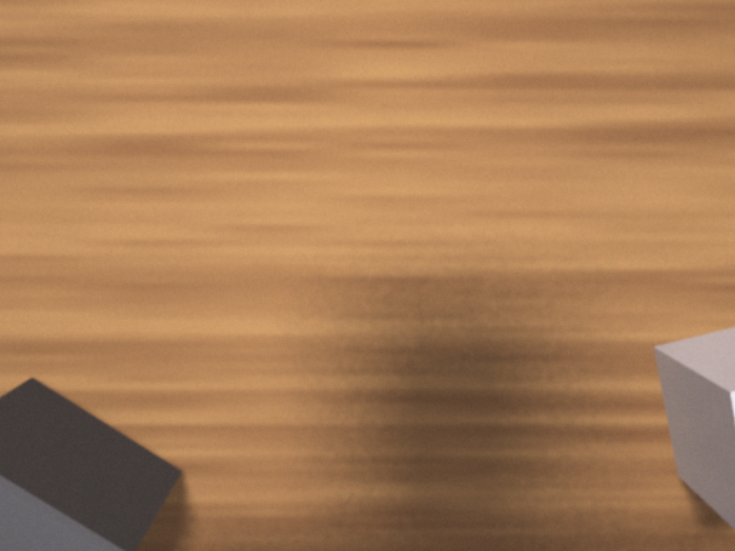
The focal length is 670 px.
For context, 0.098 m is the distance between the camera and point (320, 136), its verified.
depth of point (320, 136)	0.098 m
